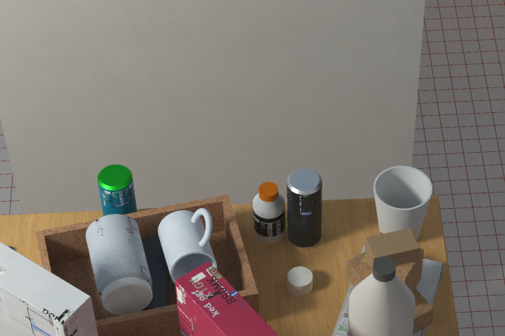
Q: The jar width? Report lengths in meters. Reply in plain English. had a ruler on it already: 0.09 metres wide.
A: From what you told me, 0.09 metres.
